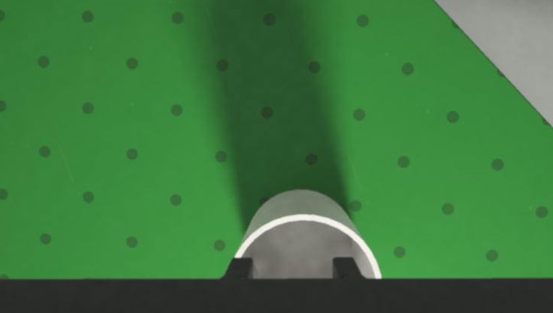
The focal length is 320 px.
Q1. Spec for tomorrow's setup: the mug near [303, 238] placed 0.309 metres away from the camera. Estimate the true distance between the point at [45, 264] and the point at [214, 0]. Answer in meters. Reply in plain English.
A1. It comes to 0.253 metres.

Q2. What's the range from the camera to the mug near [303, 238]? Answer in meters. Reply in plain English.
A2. It's about 0.255 metres away.

